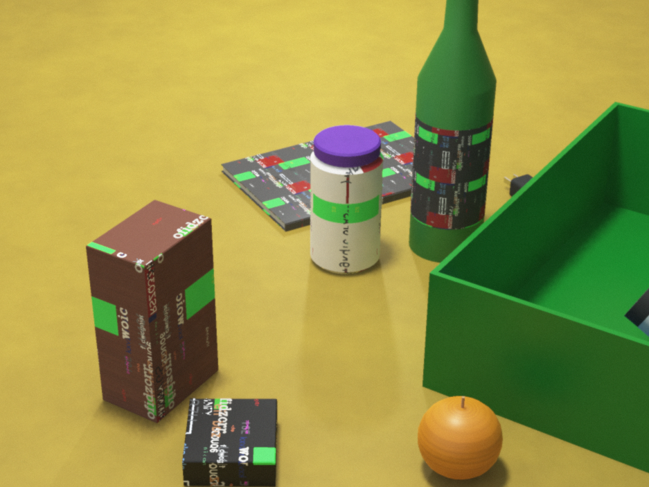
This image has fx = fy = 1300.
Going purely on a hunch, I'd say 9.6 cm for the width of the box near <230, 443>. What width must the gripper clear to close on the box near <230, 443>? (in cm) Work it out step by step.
Depth: about 105.6 cm
Endpoints: (184, 442), (276, 442)
Size in pixels = 276 - 184 = 92 px
Physical size = depth * size in pixels / focal length = 105.6 * 92 / 1300 = 7.5 cm
